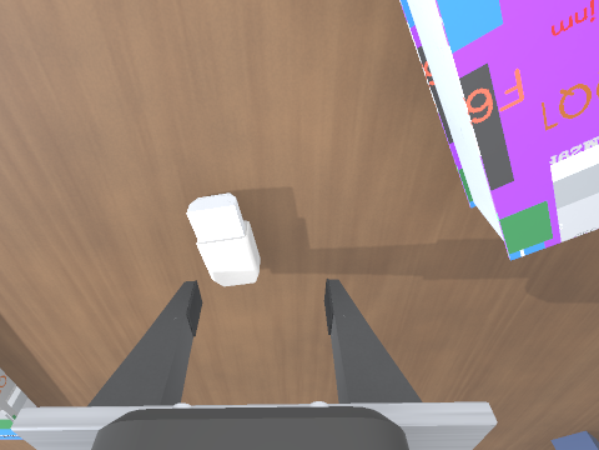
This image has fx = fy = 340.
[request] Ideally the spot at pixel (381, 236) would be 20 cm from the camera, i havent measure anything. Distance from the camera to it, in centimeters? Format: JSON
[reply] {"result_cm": 14.7}
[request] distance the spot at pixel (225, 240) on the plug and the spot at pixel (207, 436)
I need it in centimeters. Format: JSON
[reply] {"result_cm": 6.9}
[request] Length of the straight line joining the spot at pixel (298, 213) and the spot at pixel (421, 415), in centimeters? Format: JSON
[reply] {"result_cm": 7.8}
